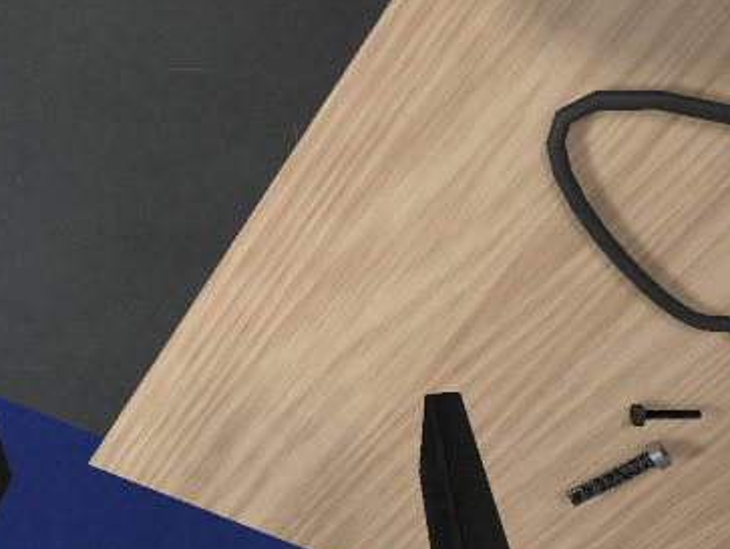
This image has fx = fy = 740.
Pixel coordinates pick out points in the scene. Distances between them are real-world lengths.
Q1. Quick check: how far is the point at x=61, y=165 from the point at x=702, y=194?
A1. About 9 inches apart.

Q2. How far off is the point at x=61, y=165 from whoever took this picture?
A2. It's about 10.1 inches away.

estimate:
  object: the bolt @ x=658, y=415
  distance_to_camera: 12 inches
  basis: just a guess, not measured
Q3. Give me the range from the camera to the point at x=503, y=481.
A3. Depth: 14 inches.

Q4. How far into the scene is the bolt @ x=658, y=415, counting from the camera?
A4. 12.8 inches.

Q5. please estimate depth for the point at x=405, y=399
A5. Maybe 12.7 inches.

